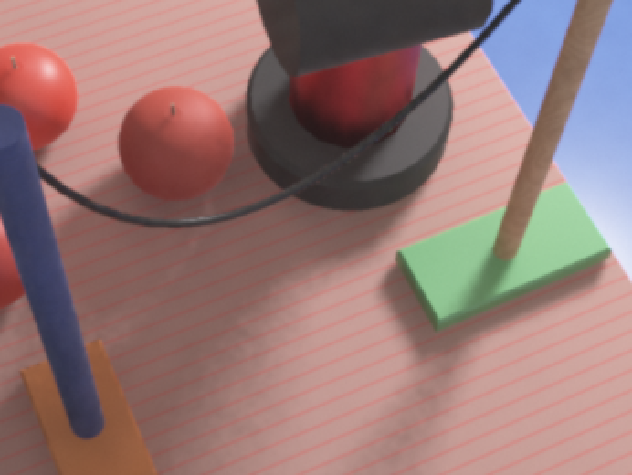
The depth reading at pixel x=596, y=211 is 1818 millimeters.
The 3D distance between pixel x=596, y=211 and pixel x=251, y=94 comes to 1069 millimeters.
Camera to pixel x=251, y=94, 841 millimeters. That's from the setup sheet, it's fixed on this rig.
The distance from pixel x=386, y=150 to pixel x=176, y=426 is 217 millimeters.
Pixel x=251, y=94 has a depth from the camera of 841 millimeters.
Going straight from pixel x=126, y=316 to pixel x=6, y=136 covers 335 millimeters.
